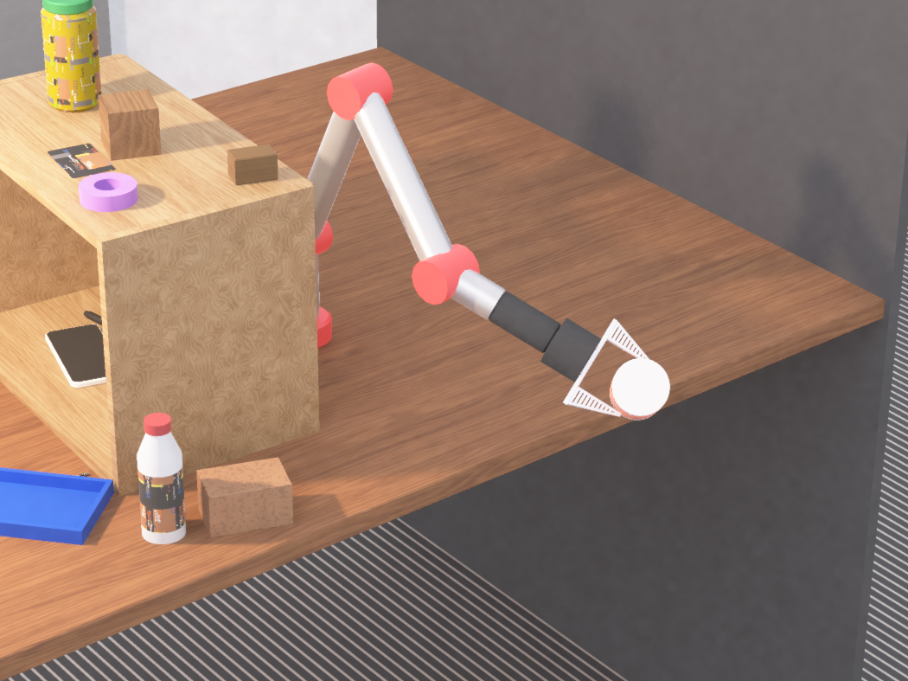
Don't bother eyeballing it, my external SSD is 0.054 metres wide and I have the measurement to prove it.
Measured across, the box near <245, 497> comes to 0.11 metres.
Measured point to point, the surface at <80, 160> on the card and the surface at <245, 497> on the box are 0.46 metres apart.
